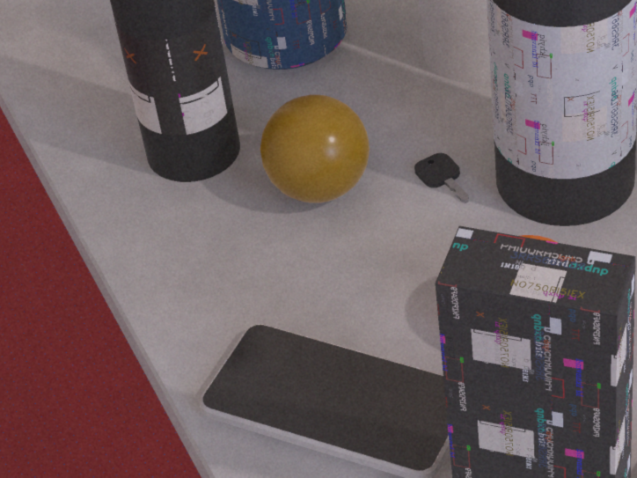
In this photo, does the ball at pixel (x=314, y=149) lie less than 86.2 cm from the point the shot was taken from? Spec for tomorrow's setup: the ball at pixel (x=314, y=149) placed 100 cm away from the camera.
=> nope
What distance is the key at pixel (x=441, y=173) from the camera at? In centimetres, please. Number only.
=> 110.9
